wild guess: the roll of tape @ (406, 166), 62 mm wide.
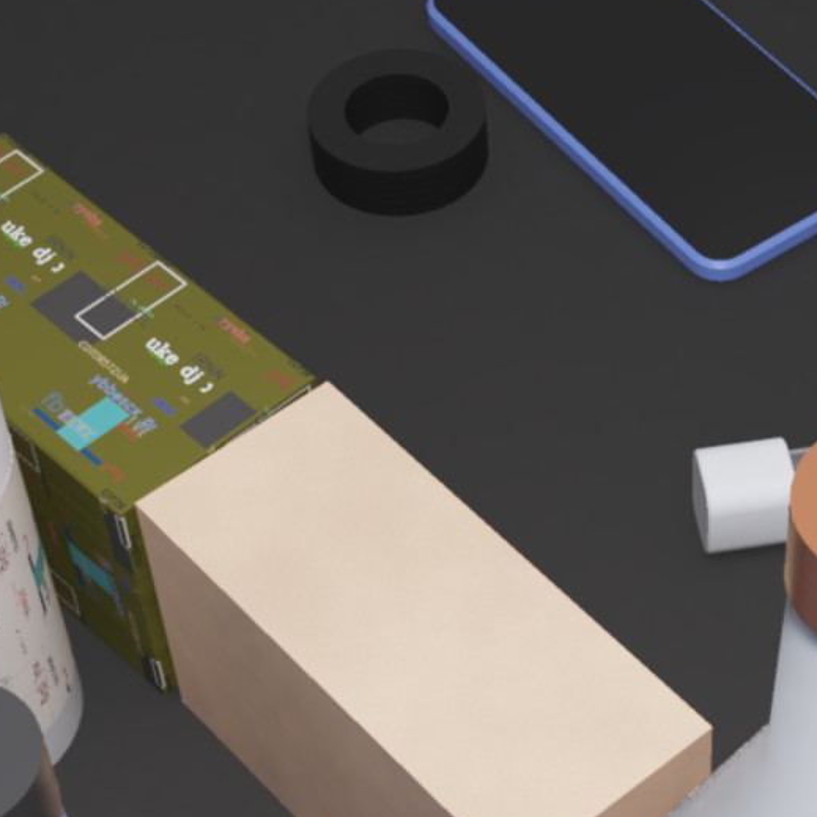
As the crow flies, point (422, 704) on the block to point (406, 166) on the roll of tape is 250 mm.
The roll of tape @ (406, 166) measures 53 mm across.
